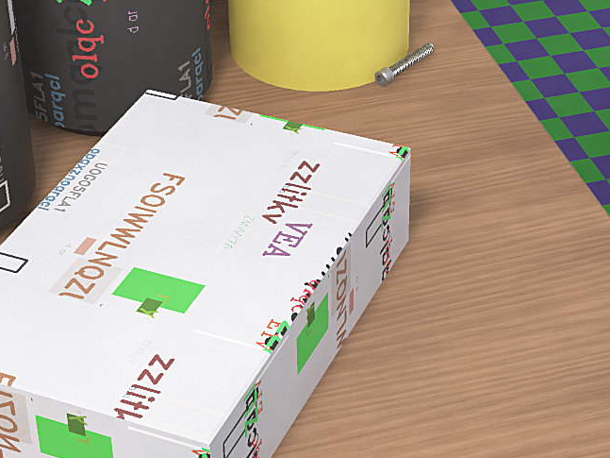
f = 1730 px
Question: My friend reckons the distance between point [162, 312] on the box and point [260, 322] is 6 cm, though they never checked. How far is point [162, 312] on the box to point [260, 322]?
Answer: 2.7 cm

